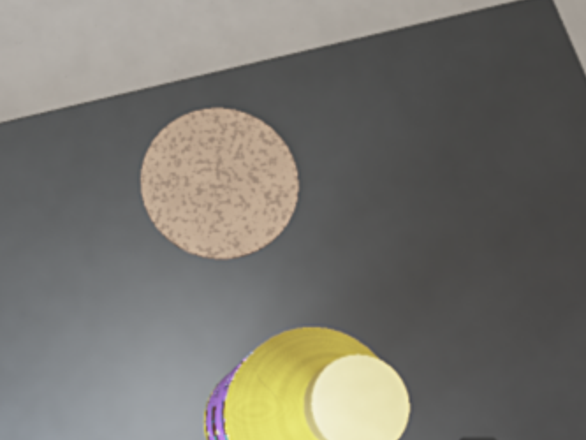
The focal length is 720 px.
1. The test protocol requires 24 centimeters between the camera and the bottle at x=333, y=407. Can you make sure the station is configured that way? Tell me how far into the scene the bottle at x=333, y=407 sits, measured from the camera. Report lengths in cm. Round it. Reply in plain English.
That's 22 centimeters.
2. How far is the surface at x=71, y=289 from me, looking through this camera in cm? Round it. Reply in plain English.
The depth is 41 centimeters.
